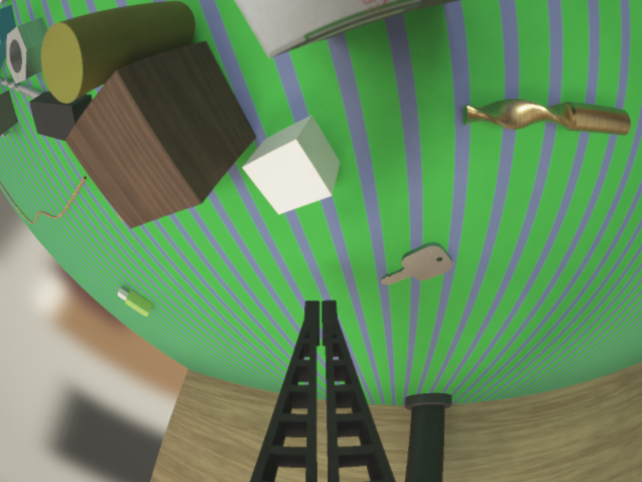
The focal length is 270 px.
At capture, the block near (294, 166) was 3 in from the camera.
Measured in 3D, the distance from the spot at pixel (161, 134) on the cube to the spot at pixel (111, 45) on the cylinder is 1 in.
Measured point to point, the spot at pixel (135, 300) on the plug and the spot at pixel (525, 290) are 14 in apart.
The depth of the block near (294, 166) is 3 in.
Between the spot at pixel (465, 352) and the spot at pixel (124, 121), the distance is 10 in.
